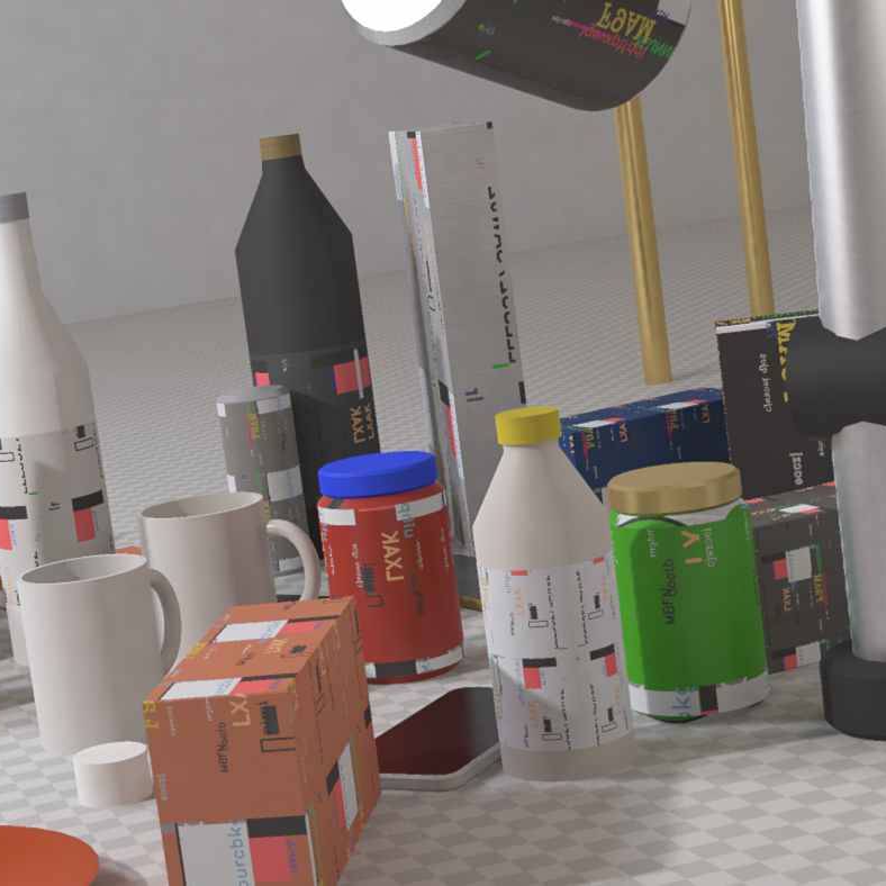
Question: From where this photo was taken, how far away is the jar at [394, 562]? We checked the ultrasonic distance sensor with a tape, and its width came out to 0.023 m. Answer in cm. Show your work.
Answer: Actual span ≈ 7.2 cm
Endpoints: (327, 576), (453, 560)
Span in the image = sqrt((453 - 327)^2 + (576 - 560)^2) = 127 px
Focal length ≈ 2300 px
Depth = focal length * actual span / span in the image = 2300 * 7.2 / 127 = 130.4 cm
